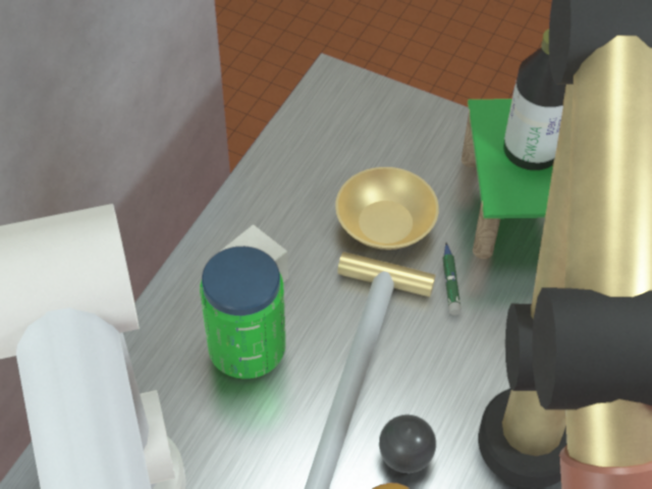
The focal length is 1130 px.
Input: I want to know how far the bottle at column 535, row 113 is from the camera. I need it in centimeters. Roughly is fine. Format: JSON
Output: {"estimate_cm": 123}
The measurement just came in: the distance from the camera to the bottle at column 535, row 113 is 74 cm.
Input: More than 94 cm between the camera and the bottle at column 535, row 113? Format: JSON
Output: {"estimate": false}
